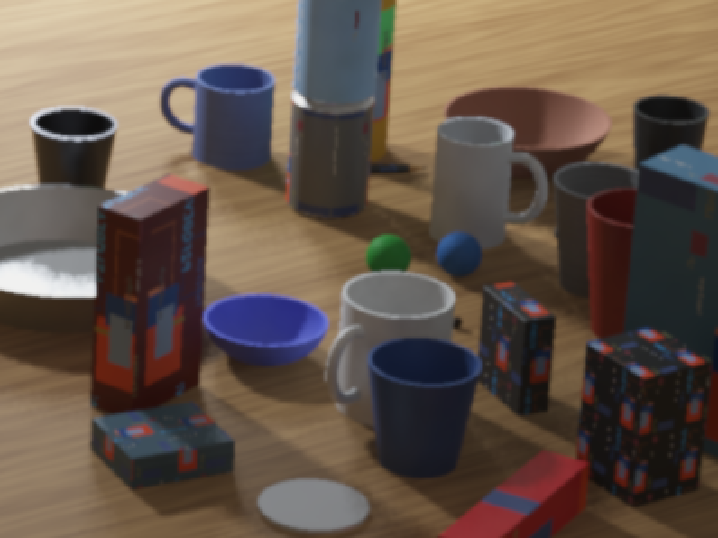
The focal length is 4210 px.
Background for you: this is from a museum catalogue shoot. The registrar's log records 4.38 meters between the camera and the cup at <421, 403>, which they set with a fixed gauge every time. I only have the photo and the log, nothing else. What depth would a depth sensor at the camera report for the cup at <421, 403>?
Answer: 4.38 meters
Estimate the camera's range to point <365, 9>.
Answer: about 4.95 meters
